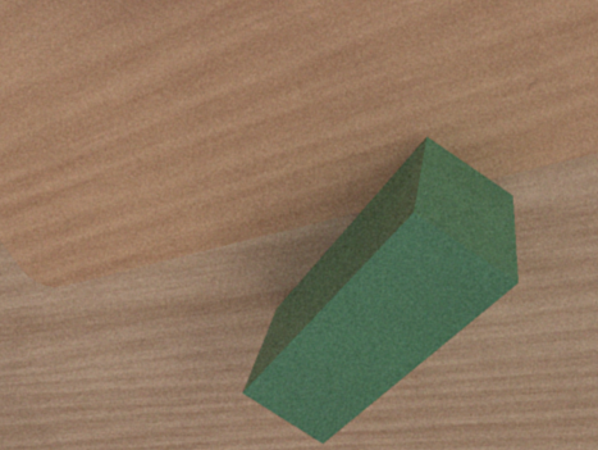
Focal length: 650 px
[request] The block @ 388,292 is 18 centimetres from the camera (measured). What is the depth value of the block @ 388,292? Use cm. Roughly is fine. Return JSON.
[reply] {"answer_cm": 18}
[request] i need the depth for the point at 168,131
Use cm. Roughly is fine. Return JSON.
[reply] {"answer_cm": 22}
